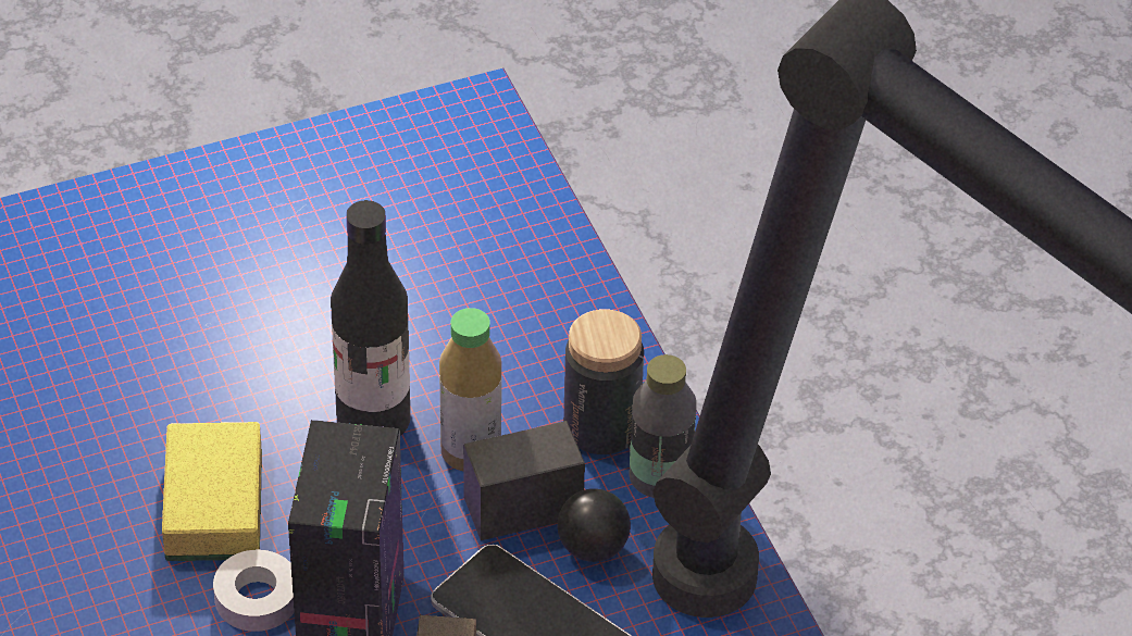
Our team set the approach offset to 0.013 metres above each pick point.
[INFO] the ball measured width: 0.06 metres
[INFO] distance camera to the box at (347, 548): 2.4 metres
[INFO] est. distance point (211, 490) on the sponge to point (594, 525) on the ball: 0.3 metres
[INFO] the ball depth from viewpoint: 2.55 metres
